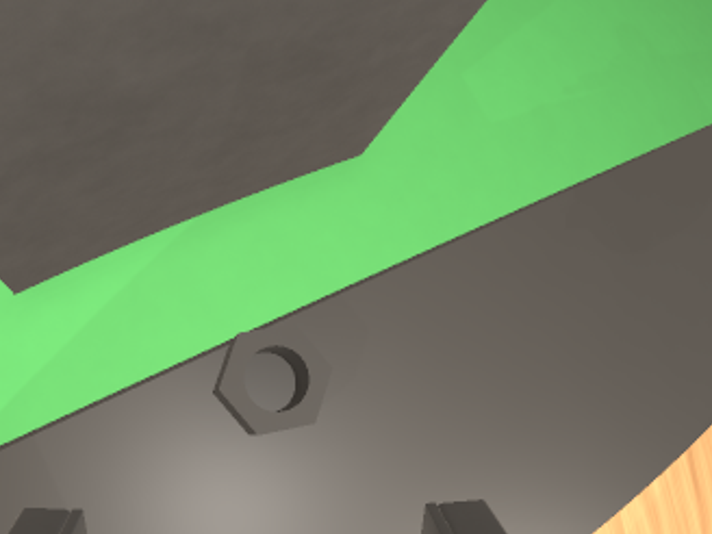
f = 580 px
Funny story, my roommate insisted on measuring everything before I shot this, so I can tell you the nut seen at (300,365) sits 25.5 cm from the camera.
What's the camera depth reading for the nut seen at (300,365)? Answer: 25.5 cm
